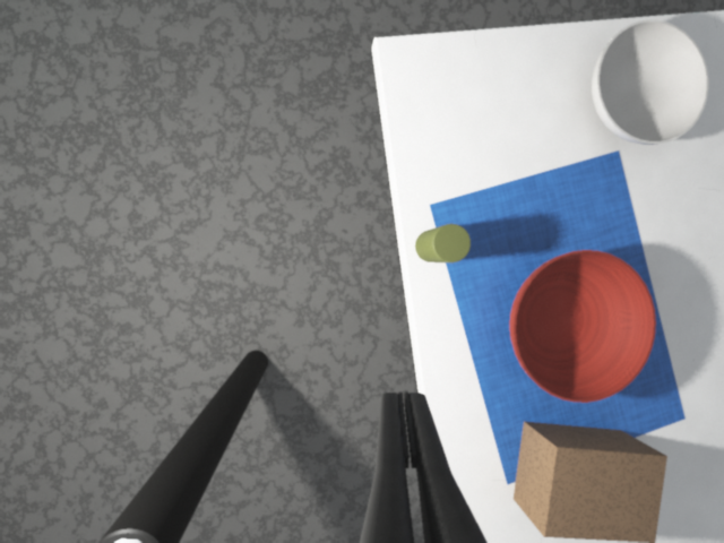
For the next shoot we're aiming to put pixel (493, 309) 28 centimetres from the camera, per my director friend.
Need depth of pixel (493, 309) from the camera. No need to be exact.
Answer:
53 centimetres
